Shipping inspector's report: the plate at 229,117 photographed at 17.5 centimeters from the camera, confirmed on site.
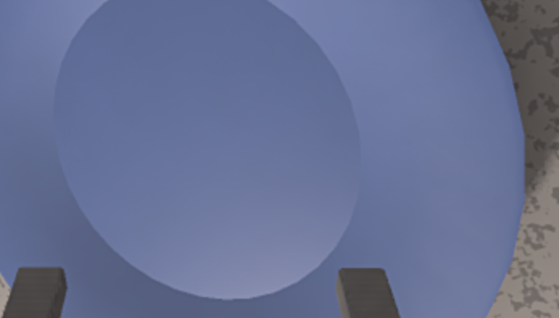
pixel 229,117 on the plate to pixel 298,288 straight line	5.7 centimeters
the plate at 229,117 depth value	17.5 centimeters
